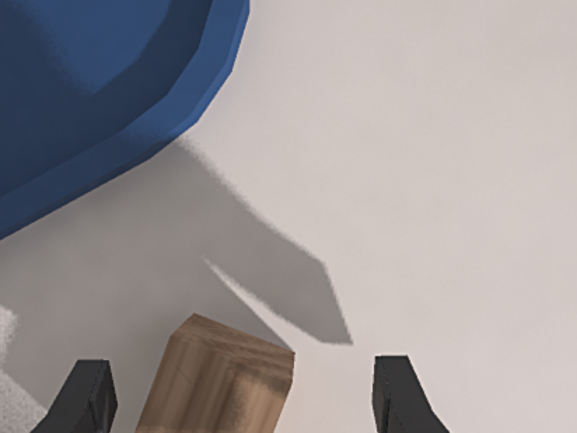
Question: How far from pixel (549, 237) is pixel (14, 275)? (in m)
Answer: ~0.147 m.

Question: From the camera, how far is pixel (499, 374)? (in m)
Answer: ~0.164 m.

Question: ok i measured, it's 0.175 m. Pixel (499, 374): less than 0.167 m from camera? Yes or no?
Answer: No.

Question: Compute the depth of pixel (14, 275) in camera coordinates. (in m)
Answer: ~0.179 m.

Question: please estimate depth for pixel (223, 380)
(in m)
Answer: ~0.147 m.

